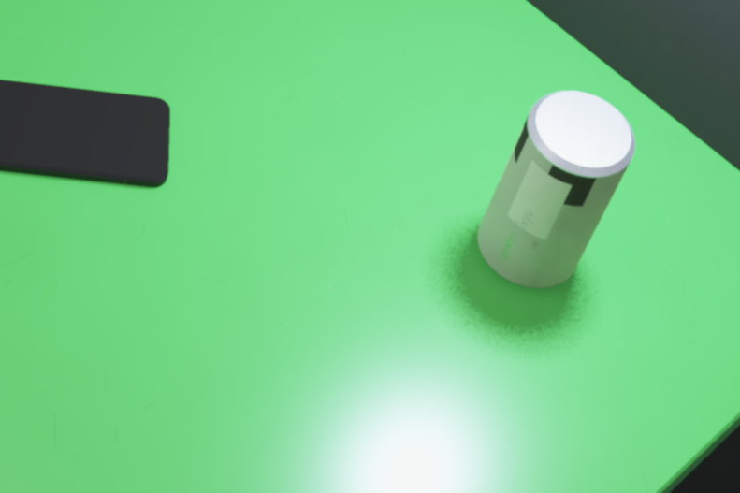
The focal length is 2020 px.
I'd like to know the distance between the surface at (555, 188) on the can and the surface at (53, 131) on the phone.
31.5 centimeters.
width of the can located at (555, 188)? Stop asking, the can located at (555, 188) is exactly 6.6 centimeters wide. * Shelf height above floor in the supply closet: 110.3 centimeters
6.6 centimeters.
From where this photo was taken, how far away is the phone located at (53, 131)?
131.6 centimeters.
